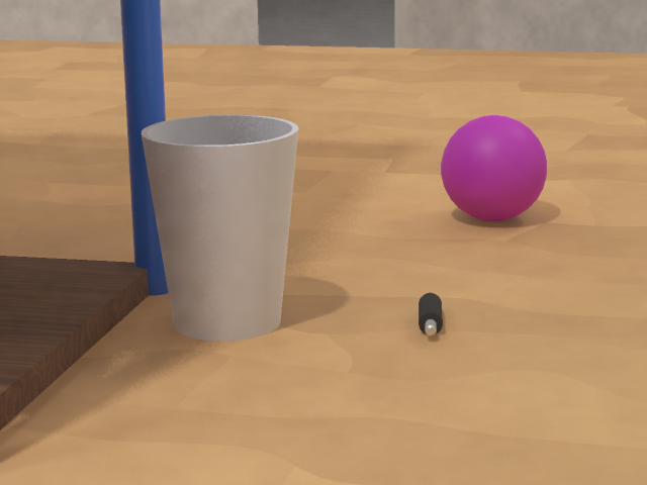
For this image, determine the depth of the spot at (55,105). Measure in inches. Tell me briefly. Estimated at 53.7 inches.
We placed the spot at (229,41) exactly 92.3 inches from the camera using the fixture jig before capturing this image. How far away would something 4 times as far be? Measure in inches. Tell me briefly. That comes to 369.2 inches.
